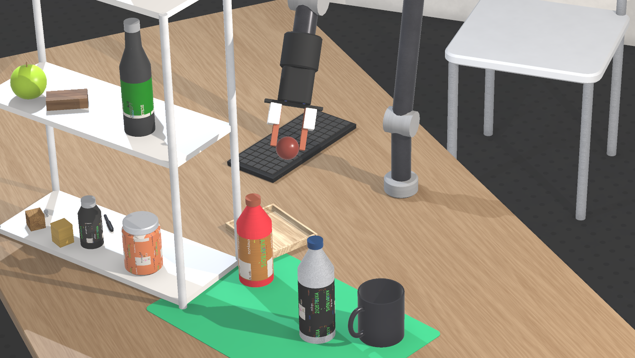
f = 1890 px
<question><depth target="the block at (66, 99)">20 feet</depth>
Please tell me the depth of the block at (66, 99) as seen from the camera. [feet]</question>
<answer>20 feet</answer>
